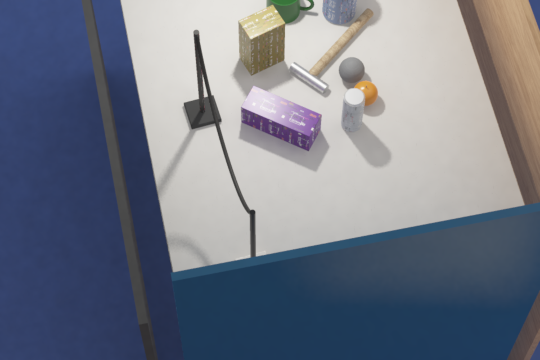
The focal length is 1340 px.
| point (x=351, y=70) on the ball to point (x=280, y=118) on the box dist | 0.23 m |
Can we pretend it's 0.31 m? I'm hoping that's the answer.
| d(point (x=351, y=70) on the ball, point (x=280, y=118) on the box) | 0.23 m |
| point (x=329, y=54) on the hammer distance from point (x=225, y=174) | 0.43 m |
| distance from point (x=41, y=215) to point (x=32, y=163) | 0.19 m |
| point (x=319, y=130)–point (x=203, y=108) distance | 0.3 m |
